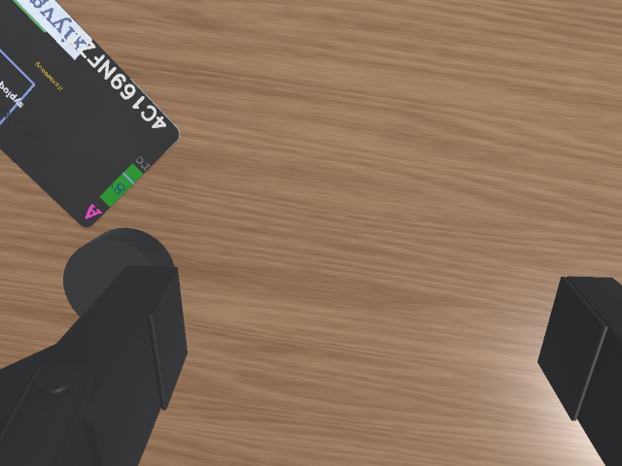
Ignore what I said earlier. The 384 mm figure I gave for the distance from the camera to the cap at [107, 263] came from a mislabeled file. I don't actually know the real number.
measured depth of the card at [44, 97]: 175 mm
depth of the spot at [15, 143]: 180 mm
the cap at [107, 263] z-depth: 175 mm
